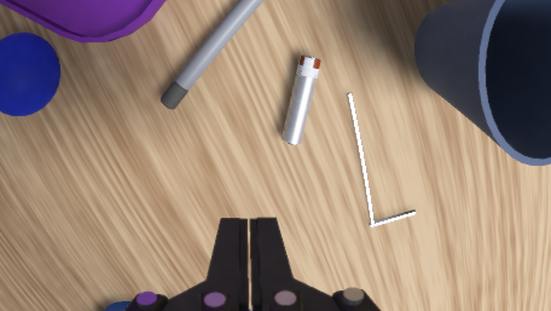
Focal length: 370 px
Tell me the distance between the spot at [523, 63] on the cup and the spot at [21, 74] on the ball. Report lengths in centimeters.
Roughly 24.4 centimetres in a straight line.
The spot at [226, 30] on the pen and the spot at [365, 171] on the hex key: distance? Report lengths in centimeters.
Around 10.4 centimetres, point to point.
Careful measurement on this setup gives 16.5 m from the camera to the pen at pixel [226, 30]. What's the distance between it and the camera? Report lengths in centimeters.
It looks closer to 16.5 centimetres, so I'd double-check that 16.5 m.
